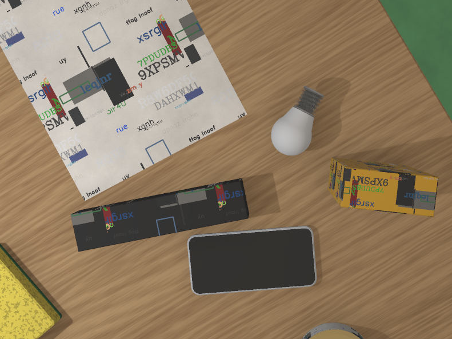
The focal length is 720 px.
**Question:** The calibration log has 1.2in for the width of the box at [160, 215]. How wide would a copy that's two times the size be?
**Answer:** 2.4in.

